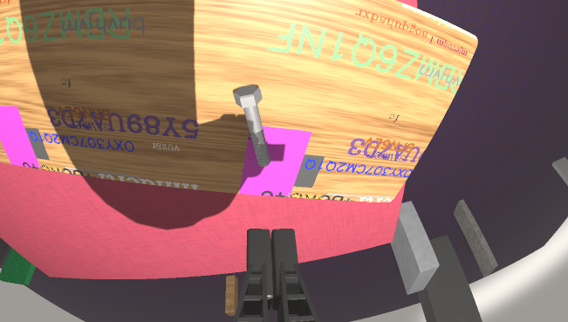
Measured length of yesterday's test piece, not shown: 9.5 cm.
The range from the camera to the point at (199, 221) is 33.2 cm.
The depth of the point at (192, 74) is 20.4 cm.
